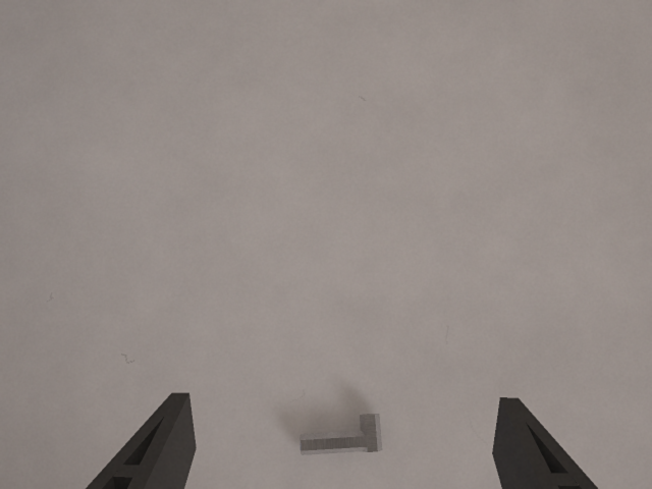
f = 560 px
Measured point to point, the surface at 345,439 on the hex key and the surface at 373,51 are 20 centimetres apart.
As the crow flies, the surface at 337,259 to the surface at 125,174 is 12 centimetres.
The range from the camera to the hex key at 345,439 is 25 centimetres.
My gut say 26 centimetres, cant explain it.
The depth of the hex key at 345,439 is 25 centimetres.
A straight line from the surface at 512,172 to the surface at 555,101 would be 5 centimetres long.
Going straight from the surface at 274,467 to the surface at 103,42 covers 24 centimetres.
